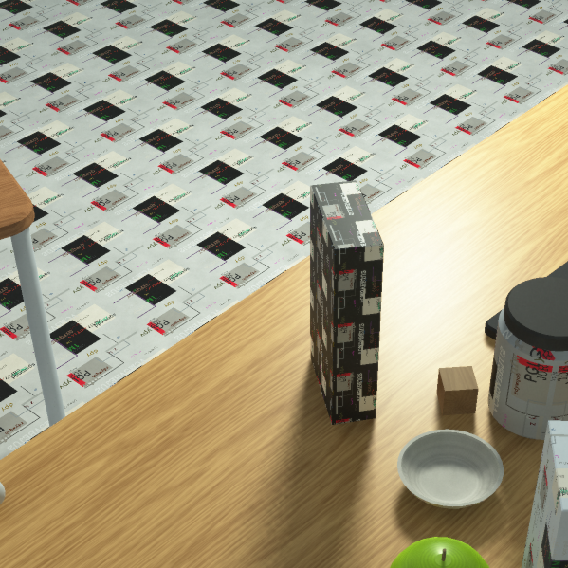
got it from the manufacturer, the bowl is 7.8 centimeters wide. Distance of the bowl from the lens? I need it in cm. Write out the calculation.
Real size: about 7.8 cm (given)
Endpoints: (397, 469), (503, 469)
Size in the image = 503 - 397 = 106 px
Focal length: about 1230 px
Distance from the camera = focal length * real size / size in the image = 1230 * 7.8 / 106 = 90.5 cm
